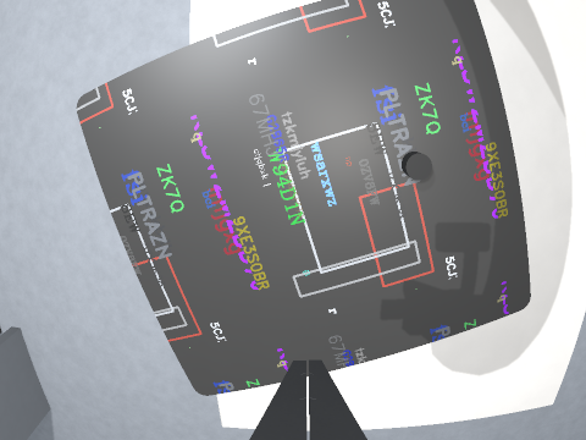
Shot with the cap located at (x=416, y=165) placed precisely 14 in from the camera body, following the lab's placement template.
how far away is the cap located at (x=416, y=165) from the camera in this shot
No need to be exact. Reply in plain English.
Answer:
The range from the camera to the cap located at (x=416, y=165) is 14 in.
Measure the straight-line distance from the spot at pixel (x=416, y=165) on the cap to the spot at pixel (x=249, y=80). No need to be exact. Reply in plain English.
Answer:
A straight line from the spot at pixel (x=416, y=165) on the cap to the spot at pixel (x=249, y=80) would be 7 in long.
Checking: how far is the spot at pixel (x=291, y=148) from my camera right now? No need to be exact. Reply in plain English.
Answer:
The depth of the spot at pixel (x=291, y=148) is 15 in.
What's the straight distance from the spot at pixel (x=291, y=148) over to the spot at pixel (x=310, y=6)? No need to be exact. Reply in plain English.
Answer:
The 3D distance between the spot at pixel (x=291, y=148) and the spot at pixel (x=310, y=6) comes to 6 in.
